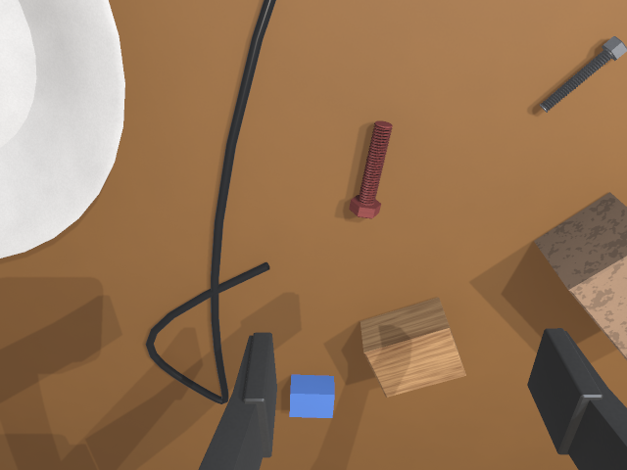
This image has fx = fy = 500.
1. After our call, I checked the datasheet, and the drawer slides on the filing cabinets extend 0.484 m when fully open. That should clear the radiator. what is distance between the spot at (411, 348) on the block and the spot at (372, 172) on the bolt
about 0.093 m
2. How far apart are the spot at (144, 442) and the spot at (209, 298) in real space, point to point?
about 0.135 m
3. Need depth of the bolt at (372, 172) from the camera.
about 0.218 m
